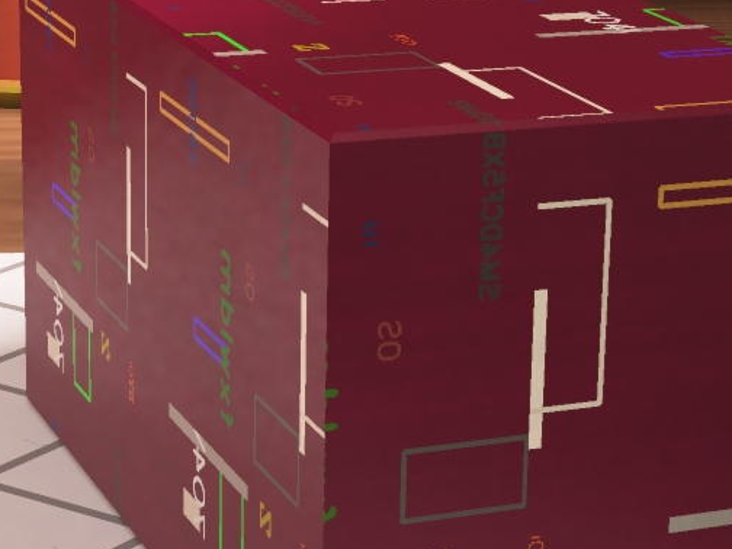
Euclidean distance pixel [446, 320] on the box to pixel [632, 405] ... 0.025 m
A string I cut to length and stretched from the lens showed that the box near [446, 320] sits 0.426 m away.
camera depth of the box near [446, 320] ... 0.426 m
